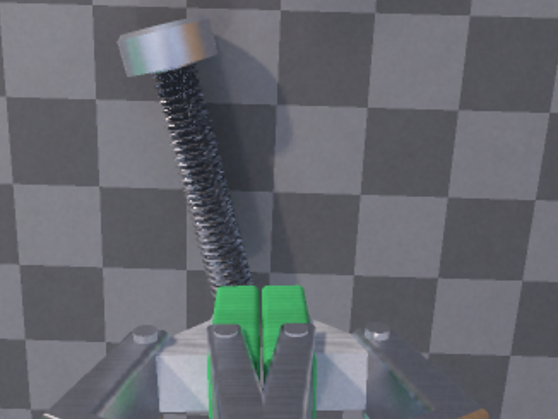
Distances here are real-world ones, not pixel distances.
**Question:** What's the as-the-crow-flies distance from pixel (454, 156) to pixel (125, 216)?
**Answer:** about 12.3 centimeters

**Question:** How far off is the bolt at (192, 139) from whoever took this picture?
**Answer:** about 20.6 centimeters

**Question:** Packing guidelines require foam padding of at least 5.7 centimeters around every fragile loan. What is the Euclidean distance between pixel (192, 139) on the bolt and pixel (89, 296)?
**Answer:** about 8.2 centimeters

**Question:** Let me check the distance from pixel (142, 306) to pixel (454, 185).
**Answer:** about 12.7 centimeters

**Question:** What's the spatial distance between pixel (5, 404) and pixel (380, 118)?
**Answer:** about 18.9 centimeters

